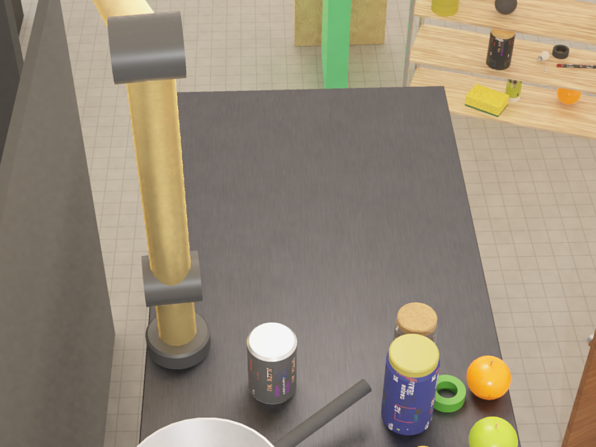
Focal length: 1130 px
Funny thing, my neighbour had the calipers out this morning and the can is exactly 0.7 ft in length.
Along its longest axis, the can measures 0.7 ft.
